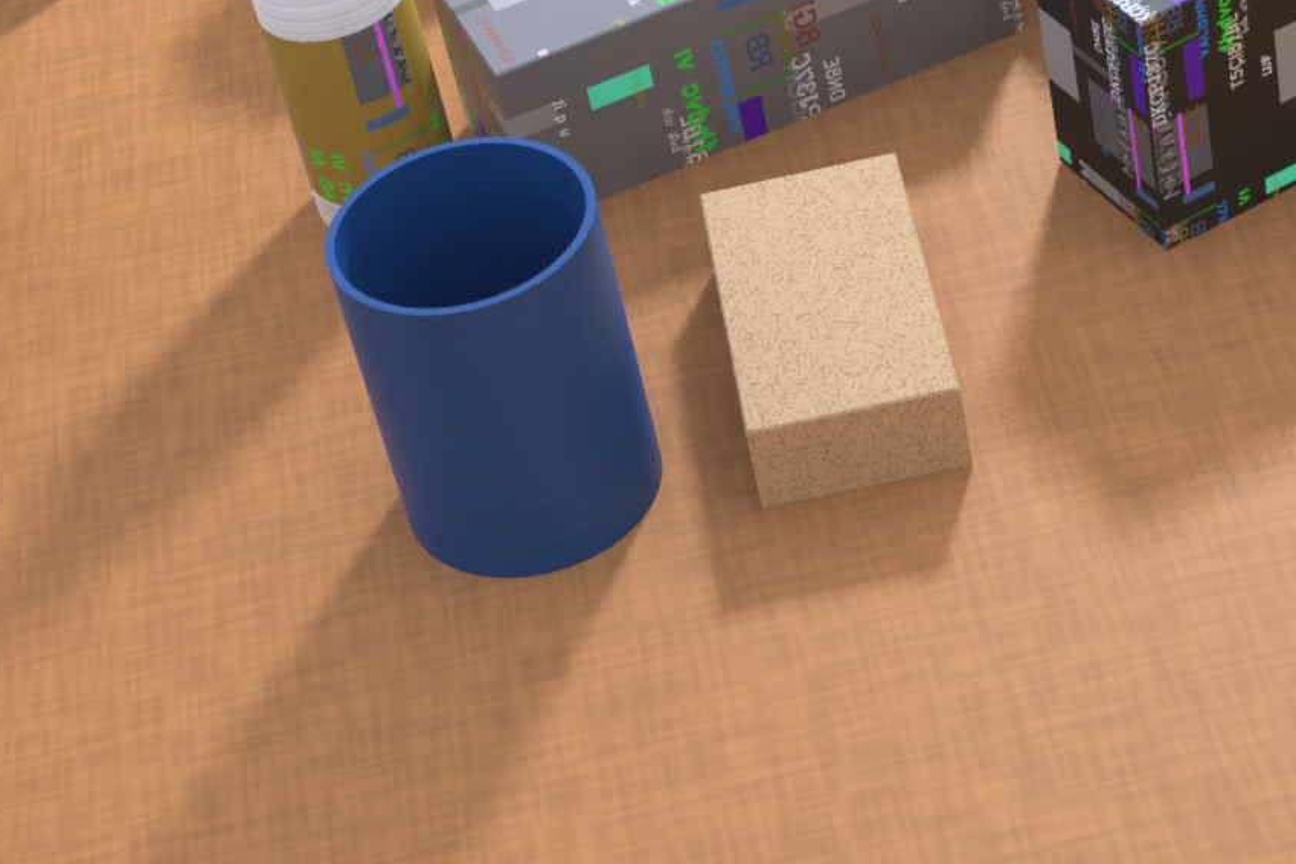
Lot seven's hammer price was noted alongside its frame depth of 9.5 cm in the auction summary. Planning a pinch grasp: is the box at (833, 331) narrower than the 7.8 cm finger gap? Yep
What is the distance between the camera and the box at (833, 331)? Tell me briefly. The box at (833, 331) sits about 110.9 cm away.
